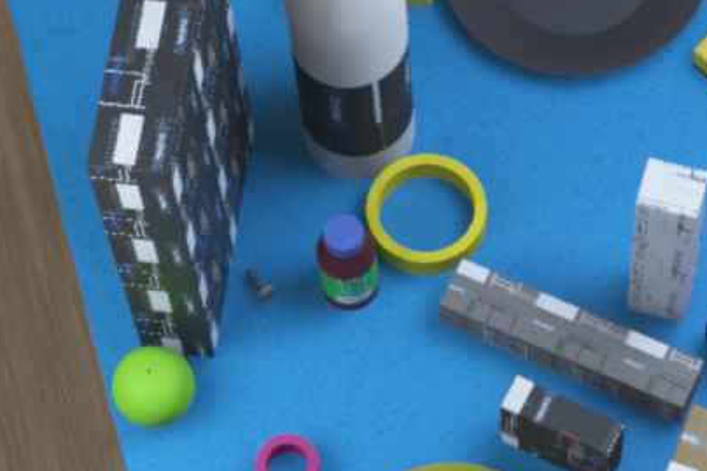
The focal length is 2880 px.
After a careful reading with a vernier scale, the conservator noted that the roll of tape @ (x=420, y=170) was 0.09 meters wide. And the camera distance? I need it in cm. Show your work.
Physical span = 9.0 cm (given)
Opposite edges: (368, 214), (485, 214)
Span in the image = 485 - 368 = 117 px
Depth = focal length · physical span / span in the image = 2880 · 9.0 / 117 = 221.5 cm
